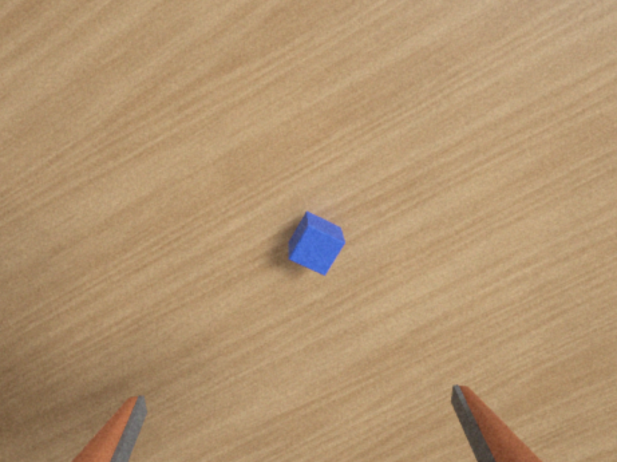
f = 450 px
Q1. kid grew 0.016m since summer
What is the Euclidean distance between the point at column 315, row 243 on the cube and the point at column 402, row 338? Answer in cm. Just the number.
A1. 8.7

